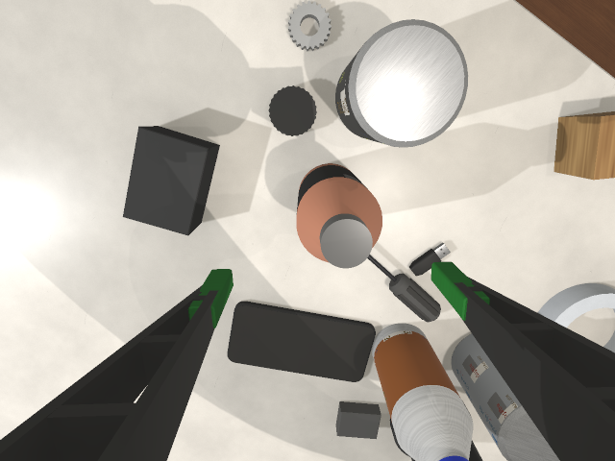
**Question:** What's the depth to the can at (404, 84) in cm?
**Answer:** ~22.3cm

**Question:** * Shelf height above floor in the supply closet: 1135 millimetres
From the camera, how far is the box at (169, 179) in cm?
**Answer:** ~30.4cm

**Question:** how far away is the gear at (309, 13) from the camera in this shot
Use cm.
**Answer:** ~30cm

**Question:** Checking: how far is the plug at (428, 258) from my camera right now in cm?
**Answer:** ~36.2cm

